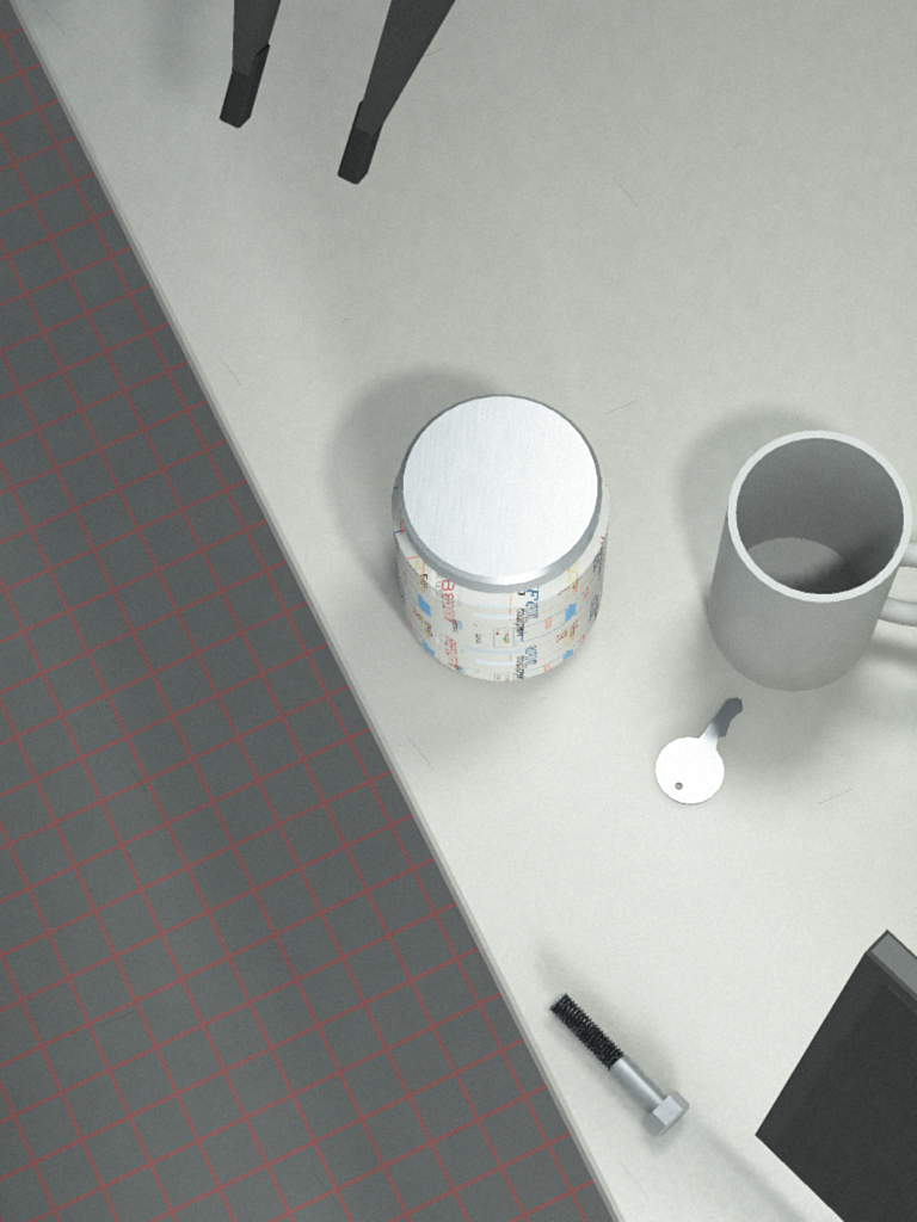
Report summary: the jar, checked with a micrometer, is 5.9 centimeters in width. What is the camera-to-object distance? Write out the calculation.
True span ≈ 5.9 cm, as given
Endpoints: (394, 537), (607, 537)
Span in pixels = 607 − 394 = 213 px
Focal length ≈ 2690 px
Depth = focal length × true span / span in pixels = 2690 × 5.9 / 213 = 74.5 cm
